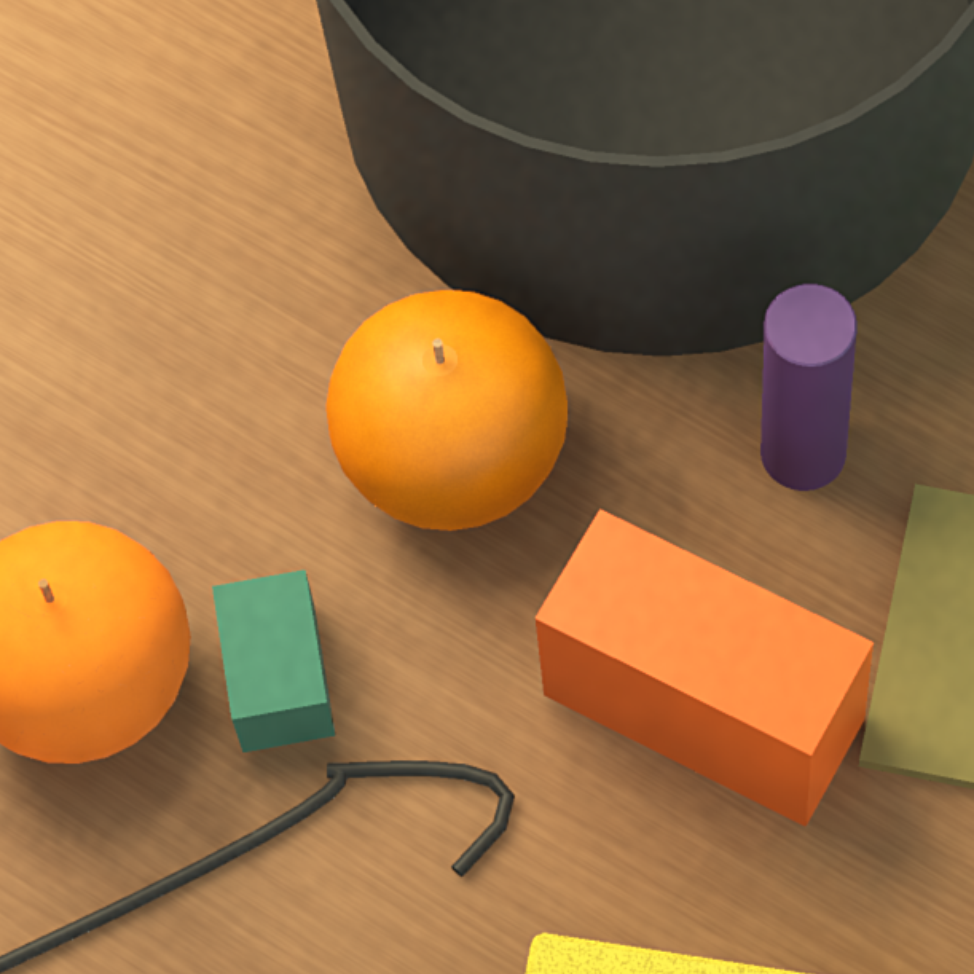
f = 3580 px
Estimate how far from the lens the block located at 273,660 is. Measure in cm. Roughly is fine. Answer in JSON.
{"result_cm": 96}

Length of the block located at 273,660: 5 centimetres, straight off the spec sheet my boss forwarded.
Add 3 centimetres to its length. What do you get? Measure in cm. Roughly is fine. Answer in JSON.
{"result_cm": 8}

